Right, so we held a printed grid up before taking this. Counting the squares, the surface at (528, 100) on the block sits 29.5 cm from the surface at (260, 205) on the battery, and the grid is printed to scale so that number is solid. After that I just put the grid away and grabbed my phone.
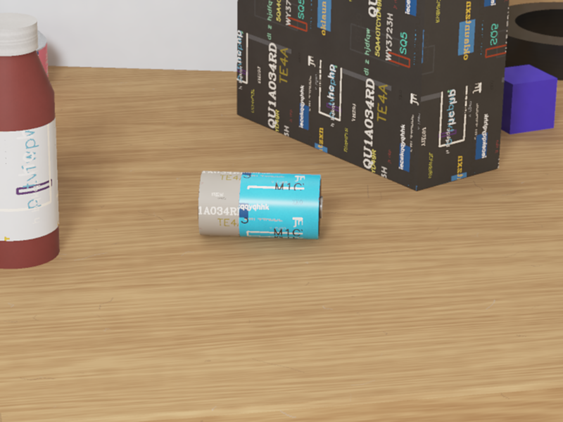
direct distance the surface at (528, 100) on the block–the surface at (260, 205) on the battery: 29.5 cm
